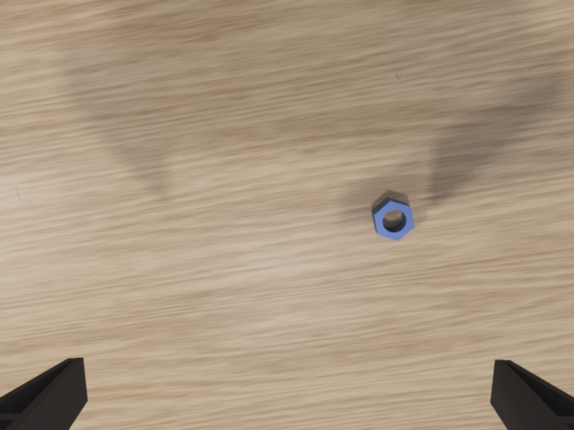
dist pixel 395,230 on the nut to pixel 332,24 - 7 cm
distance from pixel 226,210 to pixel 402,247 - 7 cm
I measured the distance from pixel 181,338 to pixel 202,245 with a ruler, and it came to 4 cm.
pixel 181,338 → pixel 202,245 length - 4 cm
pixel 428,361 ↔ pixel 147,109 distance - 14 cm
